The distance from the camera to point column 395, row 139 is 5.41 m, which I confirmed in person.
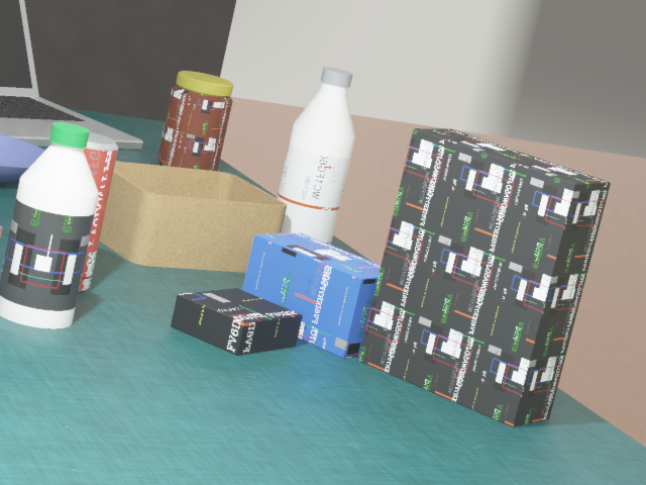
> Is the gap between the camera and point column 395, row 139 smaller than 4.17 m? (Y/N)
N
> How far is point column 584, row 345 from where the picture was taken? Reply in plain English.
That's 3.64 m.
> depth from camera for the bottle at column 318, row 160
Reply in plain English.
1.53 m.
